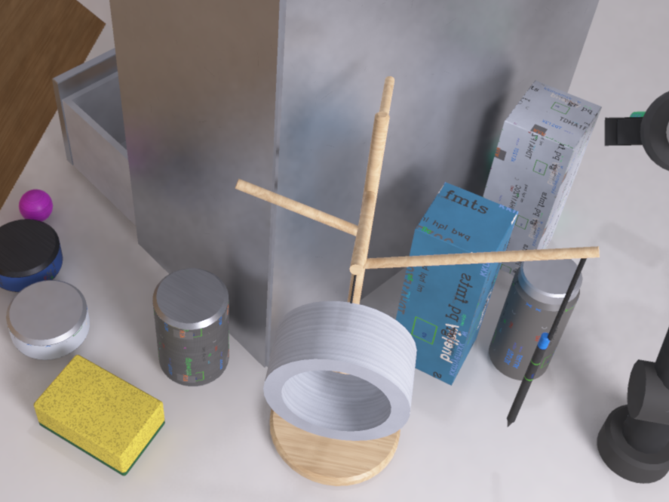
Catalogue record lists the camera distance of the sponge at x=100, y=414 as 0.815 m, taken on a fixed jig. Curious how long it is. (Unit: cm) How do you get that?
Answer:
Distance from the camera ≈ 81.5 cm (from the question)
Endpoints: (51, 383), (149, 443)
Size in the image = √((149 − 51)² + (443 − 383)²) = 115 px
Focal length ≈ 940 px
Real size = distance from the camera × size in the image ÷ focal length = 81.5 × 115 ÷ 940 = 10.0 cm
